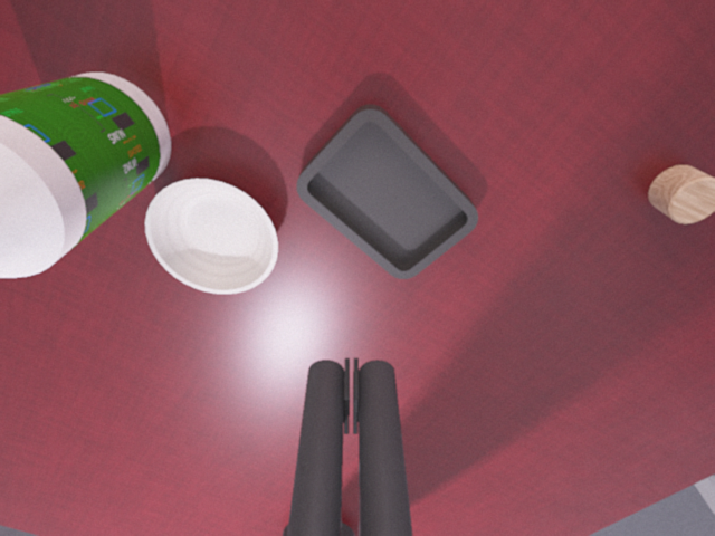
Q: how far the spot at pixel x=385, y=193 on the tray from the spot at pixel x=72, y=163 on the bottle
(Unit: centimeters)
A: 16.5 centimeters
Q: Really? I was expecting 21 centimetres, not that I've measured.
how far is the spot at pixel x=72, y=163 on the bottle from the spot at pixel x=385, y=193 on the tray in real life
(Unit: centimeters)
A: 16.5 centimeters
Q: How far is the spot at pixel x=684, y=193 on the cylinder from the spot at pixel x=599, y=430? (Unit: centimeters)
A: 25.3 centimeters
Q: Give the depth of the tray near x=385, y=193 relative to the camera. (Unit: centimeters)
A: 26.5 centimeters
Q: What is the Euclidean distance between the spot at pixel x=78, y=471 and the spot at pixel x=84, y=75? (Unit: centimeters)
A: 42.5 centimeters
